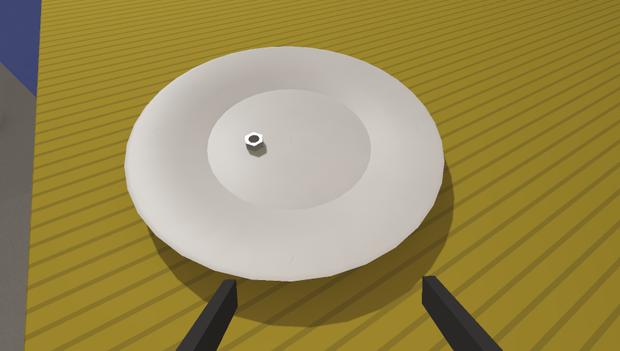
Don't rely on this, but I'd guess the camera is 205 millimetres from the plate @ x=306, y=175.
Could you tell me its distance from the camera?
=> 186 millimetres
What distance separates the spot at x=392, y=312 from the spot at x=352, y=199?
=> 70 millimetres
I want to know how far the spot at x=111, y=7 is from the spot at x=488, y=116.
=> 478 millimetres
